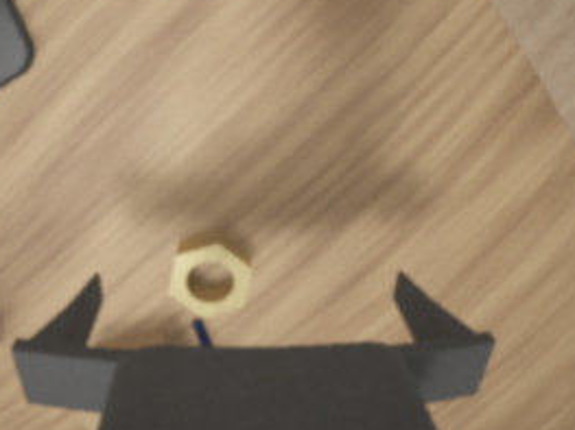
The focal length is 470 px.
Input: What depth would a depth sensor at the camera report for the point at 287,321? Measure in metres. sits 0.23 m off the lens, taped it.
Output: 0.23
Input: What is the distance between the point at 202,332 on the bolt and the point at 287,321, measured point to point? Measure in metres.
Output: 0.04
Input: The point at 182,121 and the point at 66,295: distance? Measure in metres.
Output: 0.1
